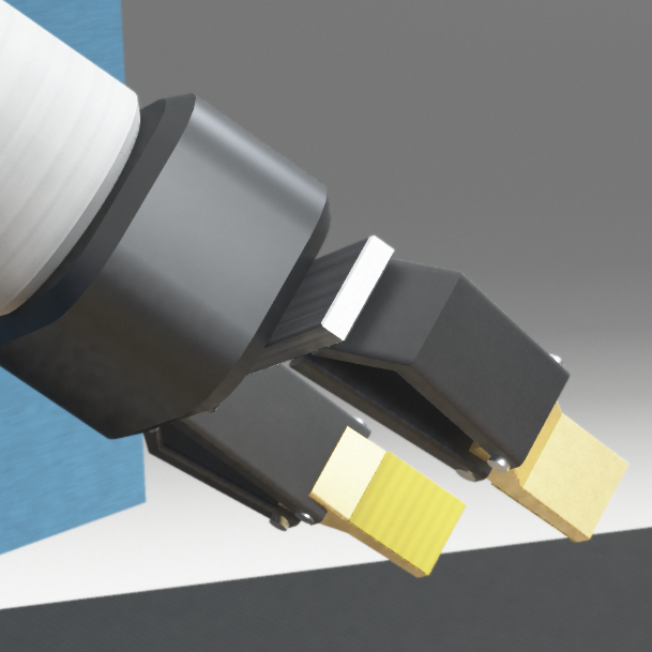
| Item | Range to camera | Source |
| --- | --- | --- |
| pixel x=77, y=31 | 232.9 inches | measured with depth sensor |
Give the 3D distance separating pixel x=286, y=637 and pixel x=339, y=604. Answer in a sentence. It comes to 7.5 inches.
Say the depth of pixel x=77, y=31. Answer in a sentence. It's 232.9 inches.
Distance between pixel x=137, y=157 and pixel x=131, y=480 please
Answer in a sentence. I get 206.9 inches.
